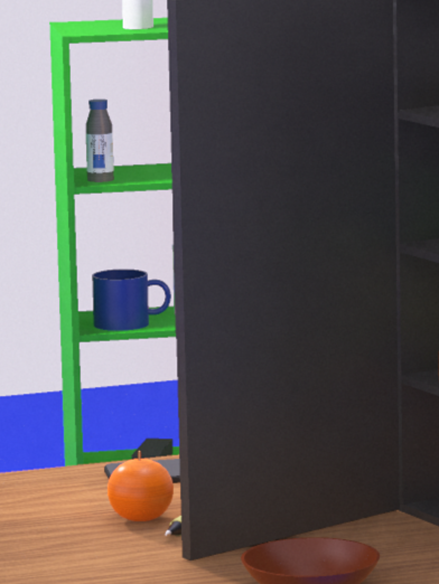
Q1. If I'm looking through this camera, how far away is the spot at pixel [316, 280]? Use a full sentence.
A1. The spot at pixel [316, 280] is at a depth of 3.46 m.

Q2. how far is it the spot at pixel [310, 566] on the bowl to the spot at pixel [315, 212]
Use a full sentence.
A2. Measured point to point, the spot at pixel [310, 566] on the bowl and the spot at pixel [315, 212] are 0.37 m apart.

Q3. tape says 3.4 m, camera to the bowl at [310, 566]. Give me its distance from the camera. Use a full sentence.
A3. Relative to the camera, the bowl at [310, 566] sits at a depth of 3.4 m.

